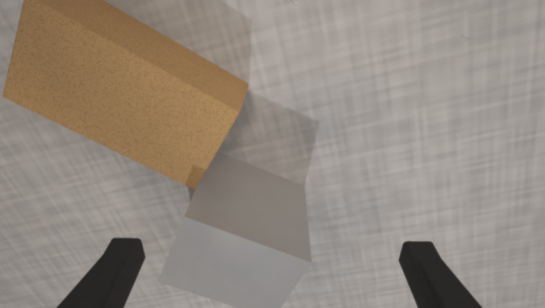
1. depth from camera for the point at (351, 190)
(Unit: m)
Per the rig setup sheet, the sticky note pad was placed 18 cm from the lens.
0.289 m.
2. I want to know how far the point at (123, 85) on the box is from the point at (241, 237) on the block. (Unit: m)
0.109 m.
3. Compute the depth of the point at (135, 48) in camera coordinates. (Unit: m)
0.191 m.
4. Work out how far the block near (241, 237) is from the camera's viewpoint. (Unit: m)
0.204 m.
